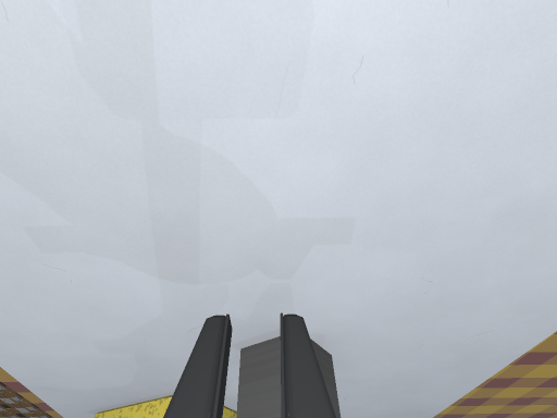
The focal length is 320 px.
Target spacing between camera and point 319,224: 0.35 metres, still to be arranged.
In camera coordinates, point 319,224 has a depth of 0.11 metres.
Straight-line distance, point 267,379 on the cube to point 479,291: 0.11 metres.
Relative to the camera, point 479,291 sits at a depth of 0.15 metres.
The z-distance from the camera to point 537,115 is 0.09 metres.
